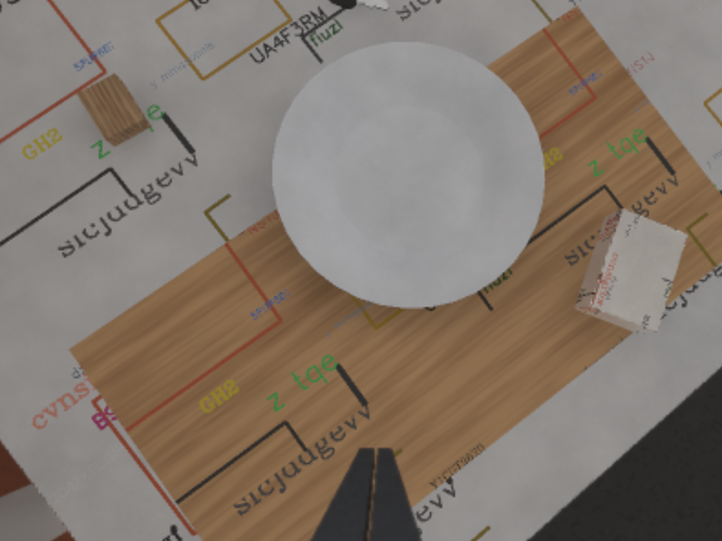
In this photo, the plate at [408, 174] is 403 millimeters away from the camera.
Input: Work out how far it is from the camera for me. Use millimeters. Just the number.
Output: 403
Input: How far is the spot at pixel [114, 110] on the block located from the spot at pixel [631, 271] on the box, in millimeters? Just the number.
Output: 358
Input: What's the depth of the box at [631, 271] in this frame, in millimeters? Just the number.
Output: 366
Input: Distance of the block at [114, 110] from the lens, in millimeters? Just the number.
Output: 401
